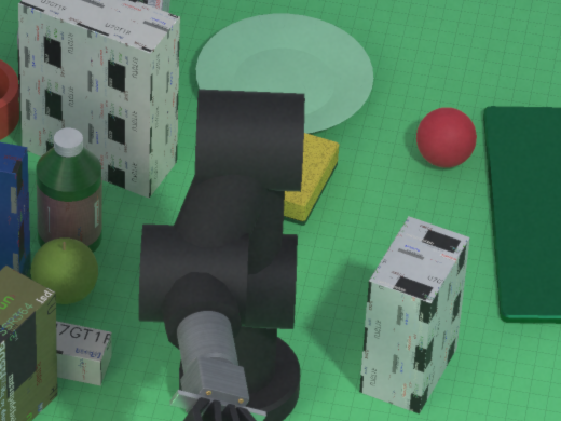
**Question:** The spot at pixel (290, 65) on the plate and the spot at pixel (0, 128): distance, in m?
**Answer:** Roughly 0.3 metres.

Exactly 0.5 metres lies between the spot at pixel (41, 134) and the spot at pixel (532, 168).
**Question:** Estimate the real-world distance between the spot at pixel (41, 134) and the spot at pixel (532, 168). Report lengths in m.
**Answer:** It comes to 0.5 metres.

